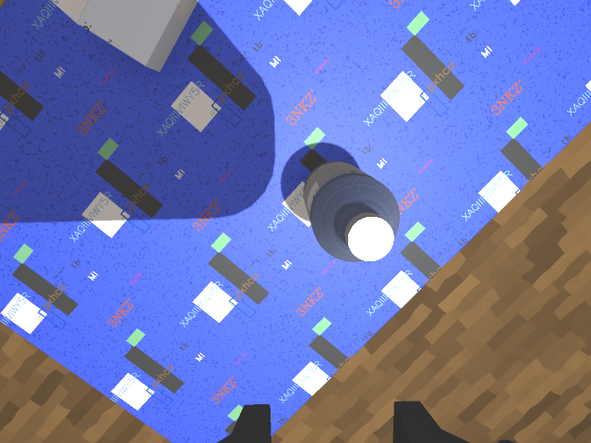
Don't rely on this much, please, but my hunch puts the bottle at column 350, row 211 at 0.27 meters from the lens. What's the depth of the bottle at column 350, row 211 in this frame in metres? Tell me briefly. Maybe 0.3 meters.
